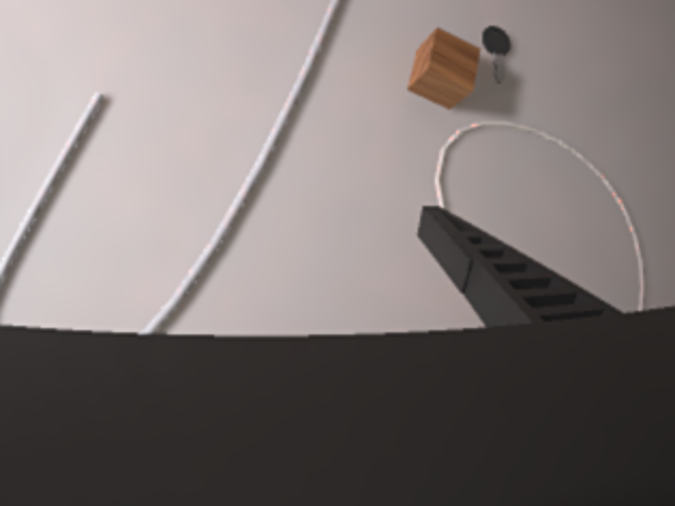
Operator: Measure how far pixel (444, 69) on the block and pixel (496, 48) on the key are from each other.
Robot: 71 millimetres.
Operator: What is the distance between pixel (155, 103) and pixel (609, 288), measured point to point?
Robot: 308 millimetres.
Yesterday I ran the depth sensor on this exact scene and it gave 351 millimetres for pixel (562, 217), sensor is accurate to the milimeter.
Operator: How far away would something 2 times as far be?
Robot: 702 millimetres.
